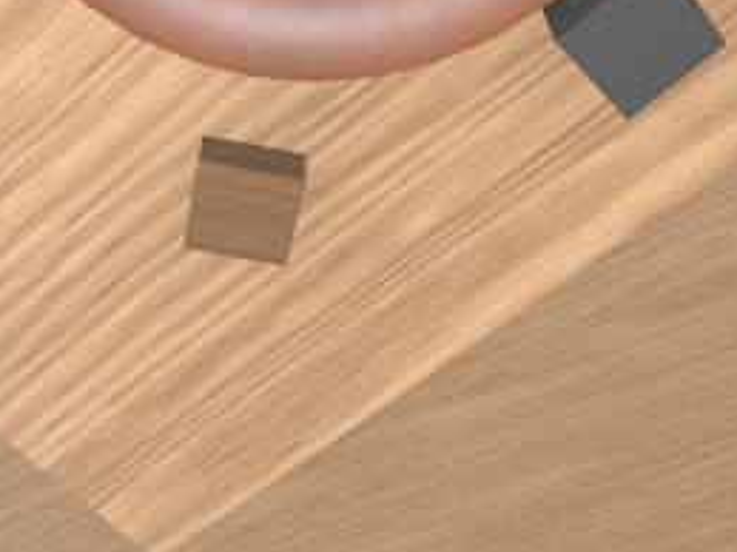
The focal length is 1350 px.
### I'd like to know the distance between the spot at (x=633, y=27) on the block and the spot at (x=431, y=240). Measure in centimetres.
Approx. 9.8 cm.

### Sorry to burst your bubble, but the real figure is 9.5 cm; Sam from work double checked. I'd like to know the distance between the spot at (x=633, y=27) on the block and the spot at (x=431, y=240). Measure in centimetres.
9.5 cm.

